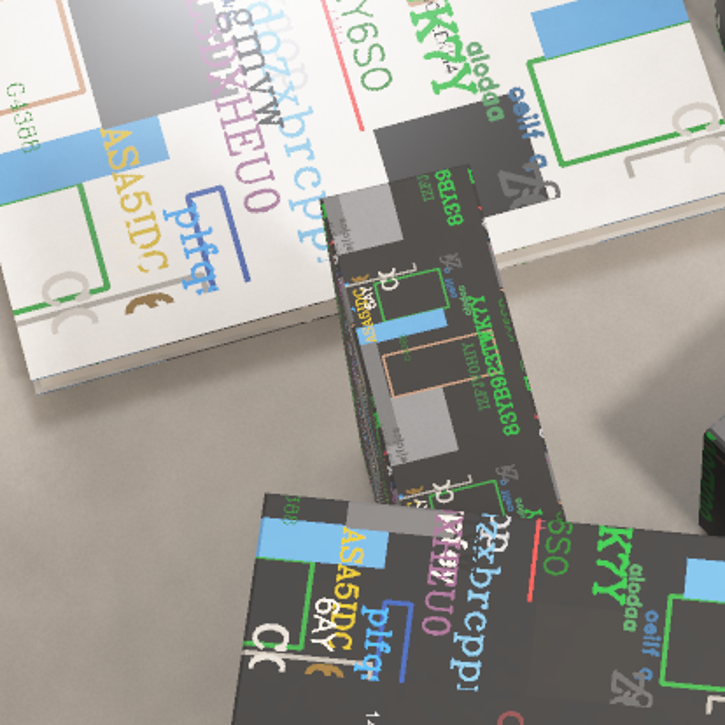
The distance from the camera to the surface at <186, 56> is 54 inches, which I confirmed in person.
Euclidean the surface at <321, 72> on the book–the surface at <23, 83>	4.2 inches
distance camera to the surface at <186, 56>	54 inches
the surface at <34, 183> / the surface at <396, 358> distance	10.9 inches
